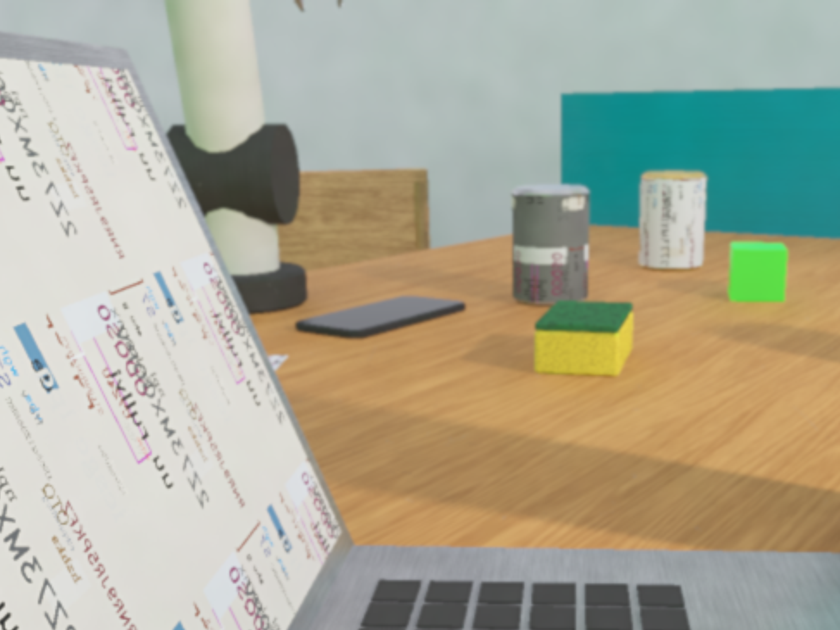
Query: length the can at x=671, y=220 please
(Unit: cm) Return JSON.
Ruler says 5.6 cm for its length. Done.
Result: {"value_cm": 5.6}
